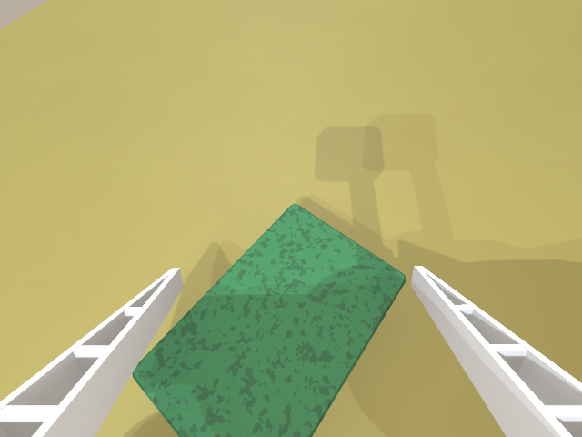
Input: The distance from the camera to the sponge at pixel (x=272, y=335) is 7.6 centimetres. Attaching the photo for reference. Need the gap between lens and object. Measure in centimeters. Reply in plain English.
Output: It's 7.6 centimetres away.
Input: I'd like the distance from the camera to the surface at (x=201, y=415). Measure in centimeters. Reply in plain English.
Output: The depth is 6.7 centimetres.
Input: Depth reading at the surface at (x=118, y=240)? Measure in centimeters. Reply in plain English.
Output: The camera is 11.3 centimetres from the surface at (x=118, y=240).
